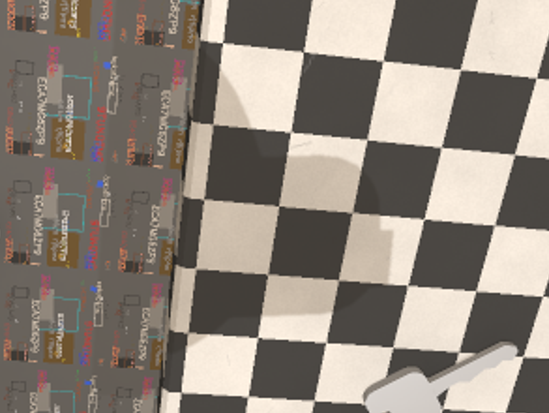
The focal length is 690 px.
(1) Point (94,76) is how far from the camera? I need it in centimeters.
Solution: 97
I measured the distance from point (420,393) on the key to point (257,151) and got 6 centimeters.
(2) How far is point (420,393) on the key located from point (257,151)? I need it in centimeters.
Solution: 6
